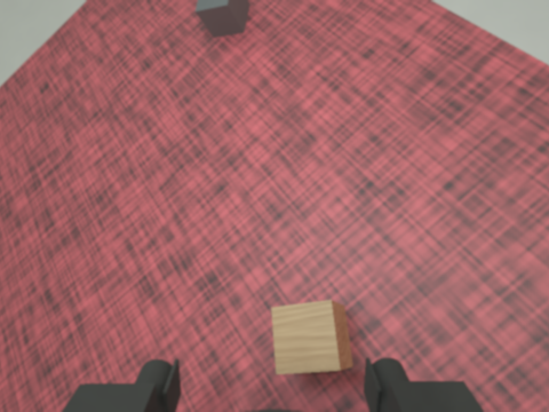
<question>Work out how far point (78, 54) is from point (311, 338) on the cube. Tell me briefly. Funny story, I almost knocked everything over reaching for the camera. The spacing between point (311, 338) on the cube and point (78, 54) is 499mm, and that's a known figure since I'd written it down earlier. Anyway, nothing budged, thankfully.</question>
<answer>I get 499mm.</answer>
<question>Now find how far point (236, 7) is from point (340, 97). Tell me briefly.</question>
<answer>I get 158mm.</answer>
